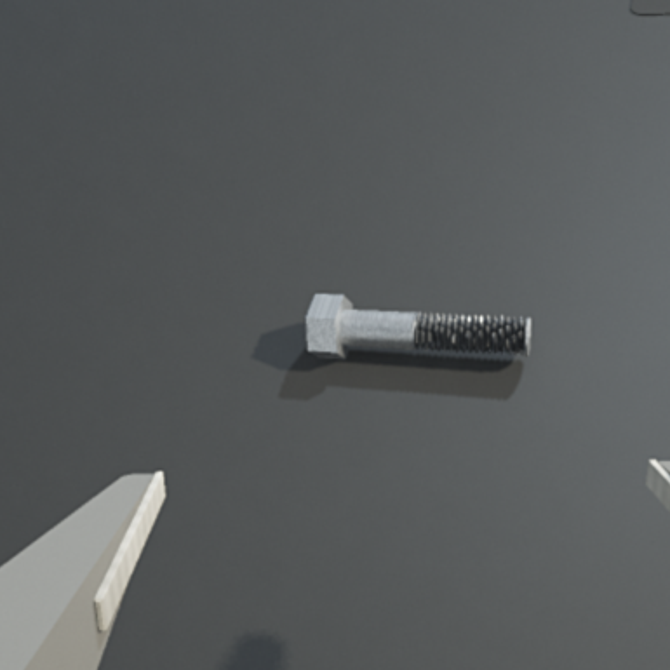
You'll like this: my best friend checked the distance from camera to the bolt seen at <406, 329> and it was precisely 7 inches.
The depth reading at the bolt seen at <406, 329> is 7 inches.
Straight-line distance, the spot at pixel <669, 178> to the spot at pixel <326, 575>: 6 inches.
